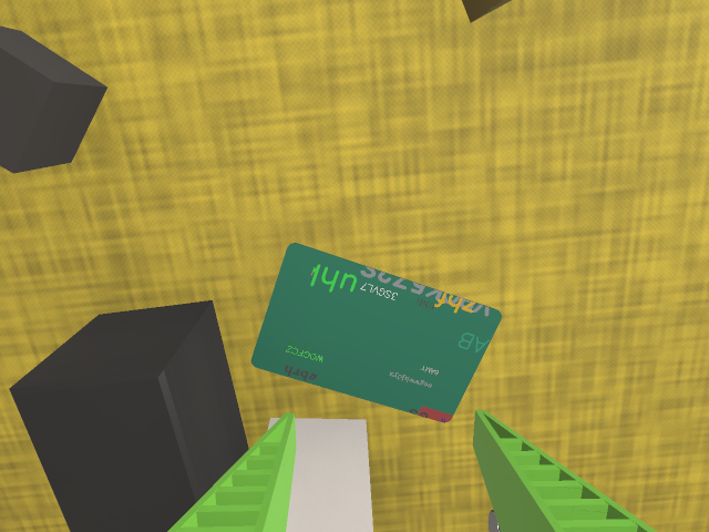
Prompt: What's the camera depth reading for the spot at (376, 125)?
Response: 15.5 cm

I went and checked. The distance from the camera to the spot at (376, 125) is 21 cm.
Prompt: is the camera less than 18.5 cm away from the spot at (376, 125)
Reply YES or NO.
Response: NO

